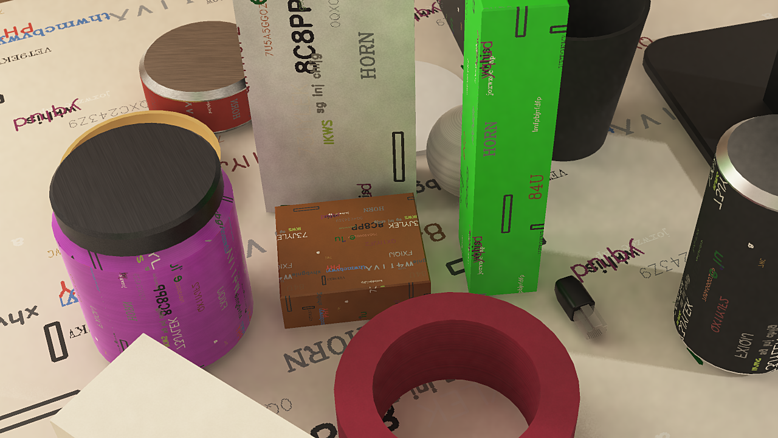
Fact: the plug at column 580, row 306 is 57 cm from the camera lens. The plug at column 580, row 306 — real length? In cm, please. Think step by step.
Depth ~ 57.0 cm (as stated)
Edge pixels: (561, 278), (598, 334)
Span in the image = sqrt((598 - 561)**2 + (334 - 278)**2) = 67 px
Focal length ~ 1030 px
Actual span = depth * span in the image / focal length = 57.0 * 67 / 1030 = 3.7 cm
